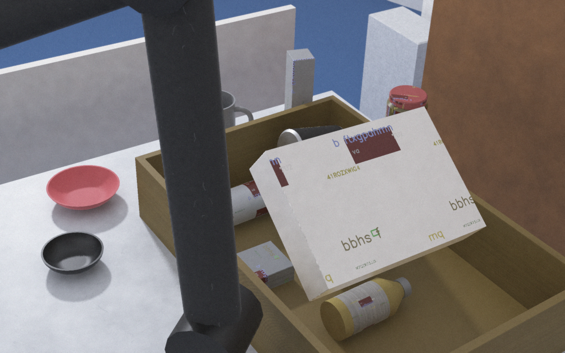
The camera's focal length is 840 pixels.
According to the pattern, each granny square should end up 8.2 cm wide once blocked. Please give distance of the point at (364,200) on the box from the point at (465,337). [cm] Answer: ~25.3 centimeters
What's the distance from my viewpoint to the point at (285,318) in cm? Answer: It's about 107.3 centimeters away.
